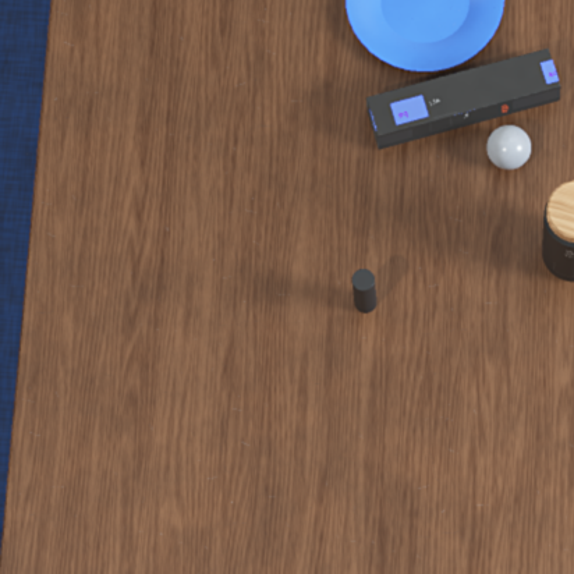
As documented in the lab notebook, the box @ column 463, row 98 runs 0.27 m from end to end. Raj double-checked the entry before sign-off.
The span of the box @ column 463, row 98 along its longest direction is 0.27 m.
